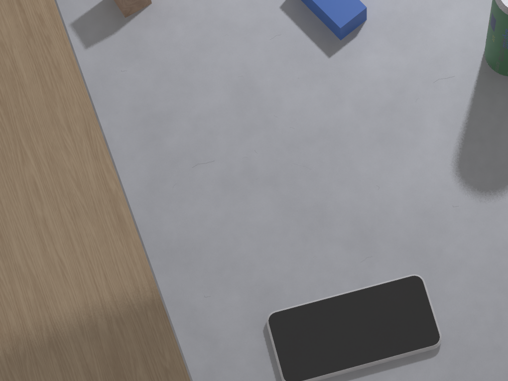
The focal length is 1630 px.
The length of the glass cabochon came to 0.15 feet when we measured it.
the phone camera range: 5 feet
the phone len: 0.5 feet
